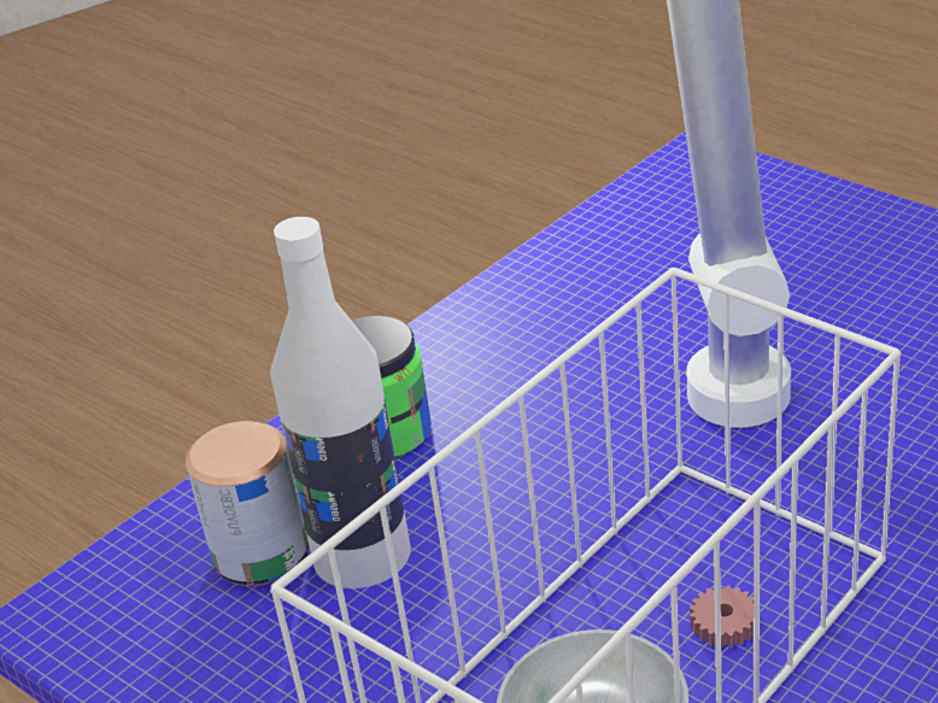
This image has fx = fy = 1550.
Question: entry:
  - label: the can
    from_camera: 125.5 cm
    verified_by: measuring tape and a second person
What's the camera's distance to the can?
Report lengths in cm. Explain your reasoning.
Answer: Depth = 125.5 cm (given)
Answer: 125.5 cm
